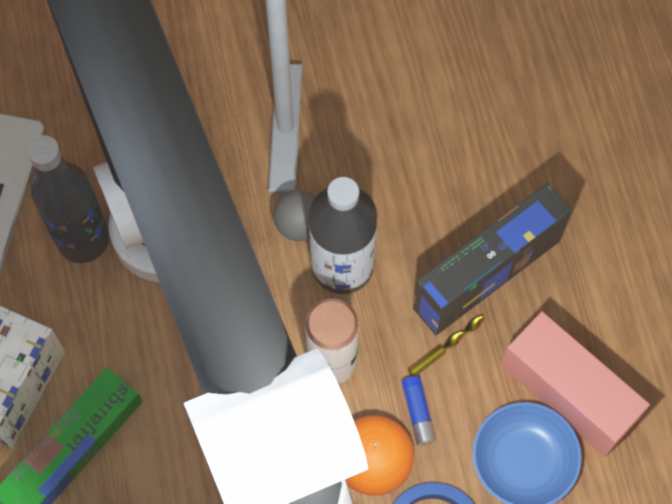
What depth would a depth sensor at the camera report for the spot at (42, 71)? Around 168 cm
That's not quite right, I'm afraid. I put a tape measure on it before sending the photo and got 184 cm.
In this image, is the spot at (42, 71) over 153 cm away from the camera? Yes
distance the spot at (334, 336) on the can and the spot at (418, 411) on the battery Around 16 cm
